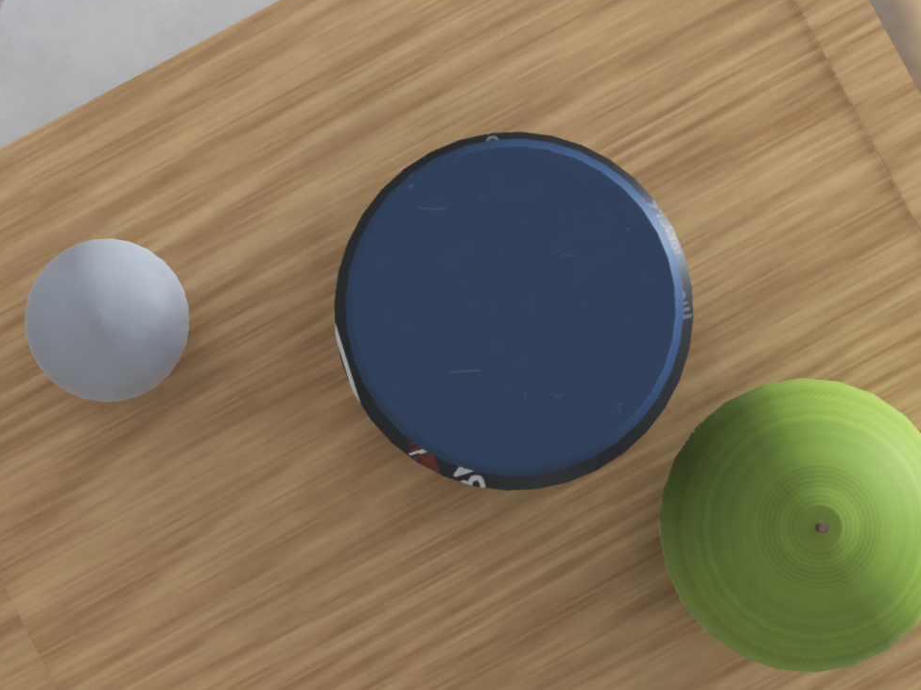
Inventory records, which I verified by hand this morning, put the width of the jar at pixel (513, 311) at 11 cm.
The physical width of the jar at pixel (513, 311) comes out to 11 cm.
